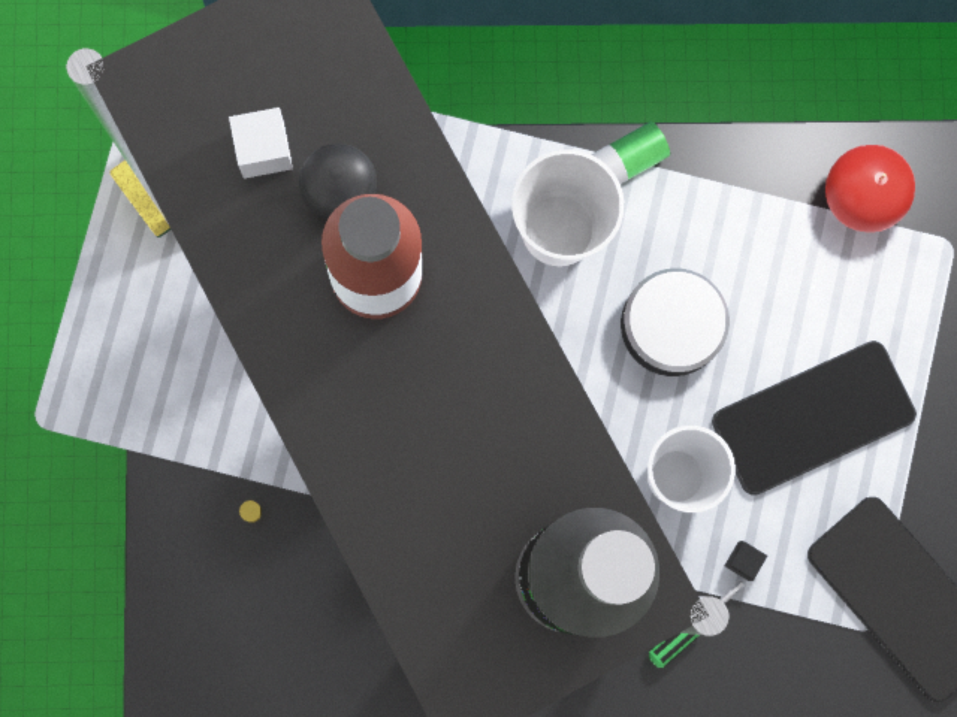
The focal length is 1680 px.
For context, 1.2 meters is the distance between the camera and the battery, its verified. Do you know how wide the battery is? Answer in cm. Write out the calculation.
Distance from the camera = 120.0 cm (your figure)
Opposite edges: (623, 138), (641, 170)
Size in pixels = √((641 - 623)² + (170 - 138)²) = 37 px
Physical size = distance from the camera · size in pixels / focal length = 120.0 · 37 / 1680 = 2.6 cm
